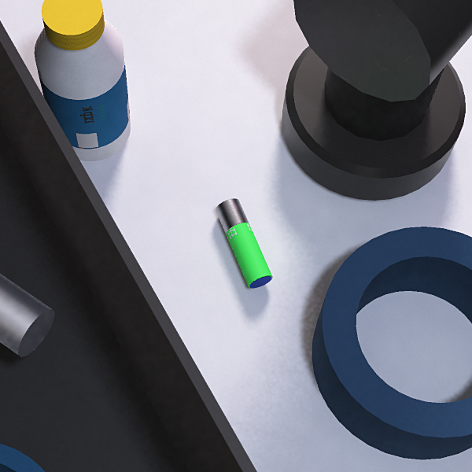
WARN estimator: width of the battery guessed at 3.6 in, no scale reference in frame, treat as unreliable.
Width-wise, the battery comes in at 0.5 in.
